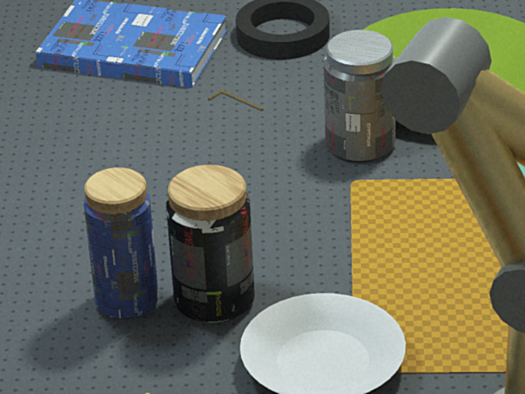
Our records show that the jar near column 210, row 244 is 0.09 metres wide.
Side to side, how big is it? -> 0.09 metres
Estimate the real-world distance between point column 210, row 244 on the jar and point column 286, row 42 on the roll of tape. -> 0.58 metres
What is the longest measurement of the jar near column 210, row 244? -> 0.18 metres
